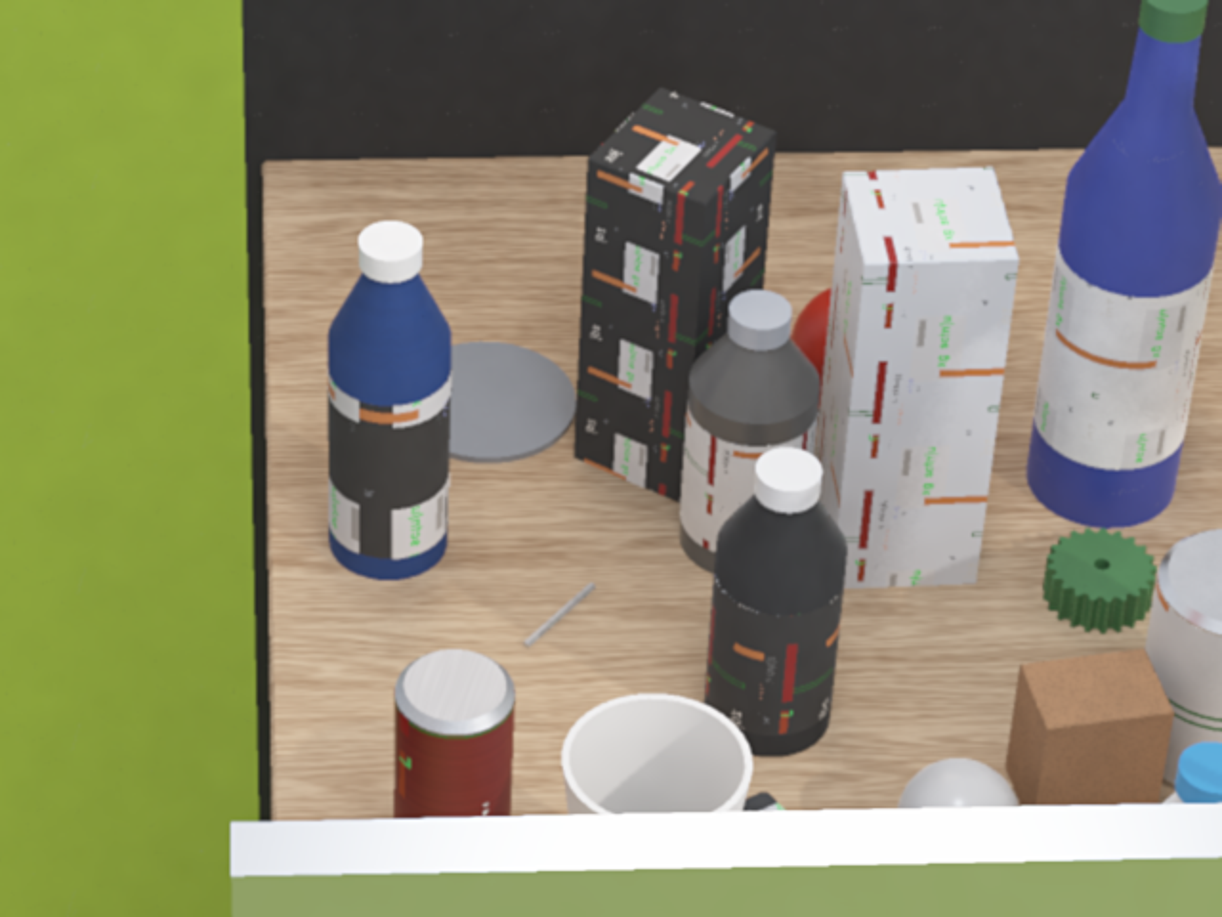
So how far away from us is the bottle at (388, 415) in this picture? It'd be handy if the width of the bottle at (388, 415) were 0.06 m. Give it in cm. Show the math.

Real size ~ 5.8 cm
Endpoints: (329, 401), (449, 401)
Apparent size = 449 - 329 = 120 px
Focal length ~ 4220 px
Distance from the camera = focal length * real size / apparent size = 4220 * 5.8 / 120 = 204.0 cm
